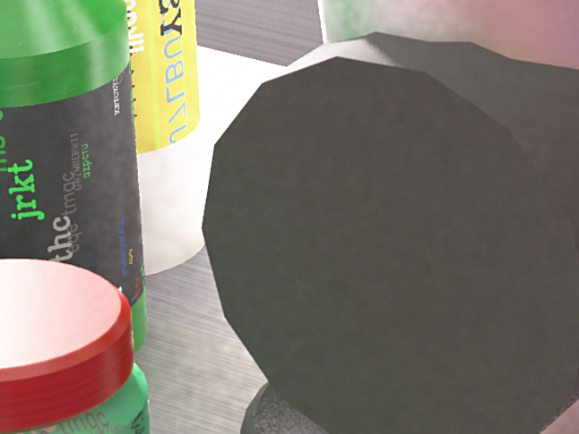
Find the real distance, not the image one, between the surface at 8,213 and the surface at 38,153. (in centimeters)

2

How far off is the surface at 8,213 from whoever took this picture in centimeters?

85.7

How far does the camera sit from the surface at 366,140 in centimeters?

70.2

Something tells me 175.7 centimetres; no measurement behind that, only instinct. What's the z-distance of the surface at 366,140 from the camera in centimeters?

70.2

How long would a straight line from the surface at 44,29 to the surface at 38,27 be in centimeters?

0.2

